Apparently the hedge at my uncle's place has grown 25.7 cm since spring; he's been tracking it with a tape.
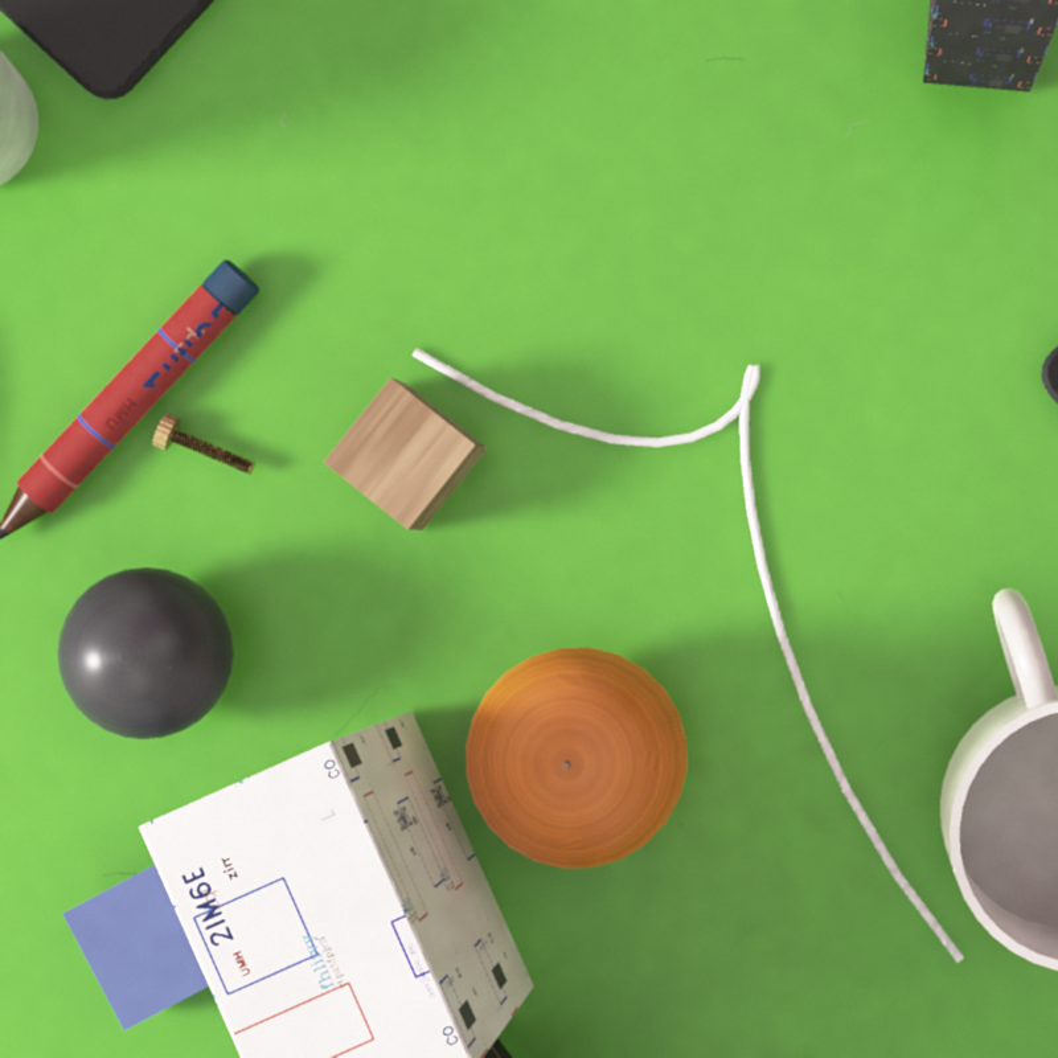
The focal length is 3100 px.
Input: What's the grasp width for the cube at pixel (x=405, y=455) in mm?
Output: approx. 39 mm
